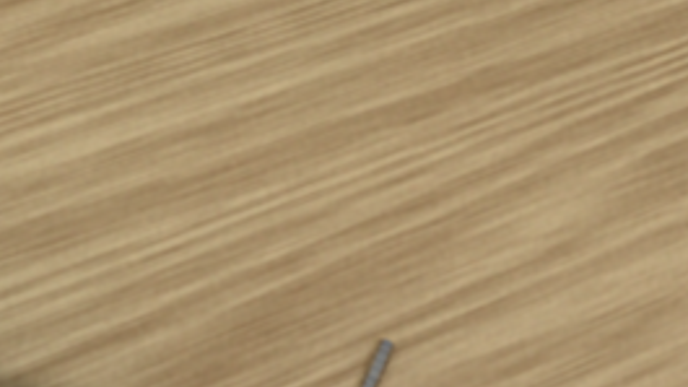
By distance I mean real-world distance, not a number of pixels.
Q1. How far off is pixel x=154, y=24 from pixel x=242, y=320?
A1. Roughly 4.3 inches.

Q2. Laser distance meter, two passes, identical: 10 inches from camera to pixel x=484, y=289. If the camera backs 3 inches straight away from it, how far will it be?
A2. 13 inches.

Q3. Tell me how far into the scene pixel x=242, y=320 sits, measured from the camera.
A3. Roughly 9.5 inches.

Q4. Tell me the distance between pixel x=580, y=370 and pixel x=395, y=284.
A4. Roughly 2 inches.

